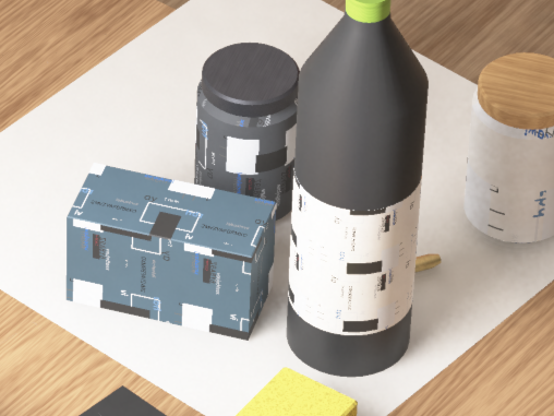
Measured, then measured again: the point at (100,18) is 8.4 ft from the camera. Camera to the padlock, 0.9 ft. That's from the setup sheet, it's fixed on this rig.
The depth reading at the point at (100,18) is 8.4 ft.
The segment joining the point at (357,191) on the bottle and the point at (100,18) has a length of 1.2 ft.
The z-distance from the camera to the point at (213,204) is 7.7 ft.
